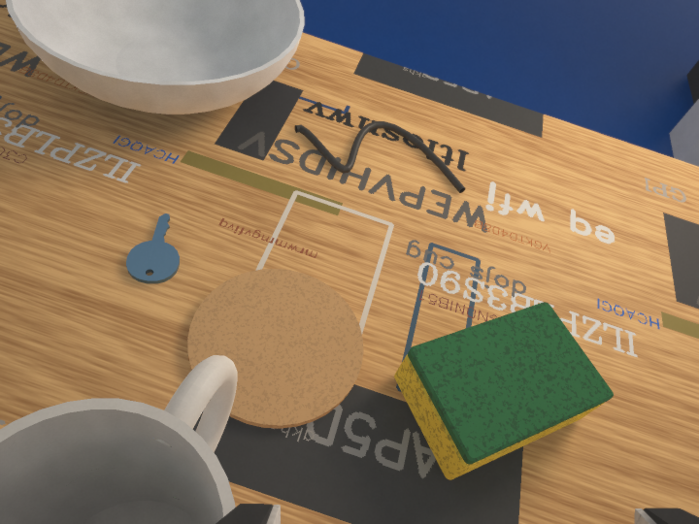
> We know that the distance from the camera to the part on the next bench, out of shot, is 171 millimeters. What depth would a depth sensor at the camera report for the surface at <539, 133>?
422 millimeters
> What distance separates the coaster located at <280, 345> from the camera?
266 millimeters
